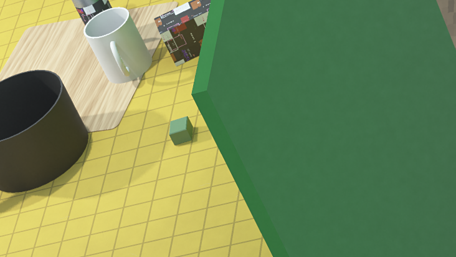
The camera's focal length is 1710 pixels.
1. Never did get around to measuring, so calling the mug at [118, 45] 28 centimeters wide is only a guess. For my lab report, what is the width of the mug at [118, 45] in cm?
9 centimeters, roughly.
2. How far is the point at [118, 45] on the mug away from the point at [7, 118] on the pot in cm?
Straight line: 24 centimeters.
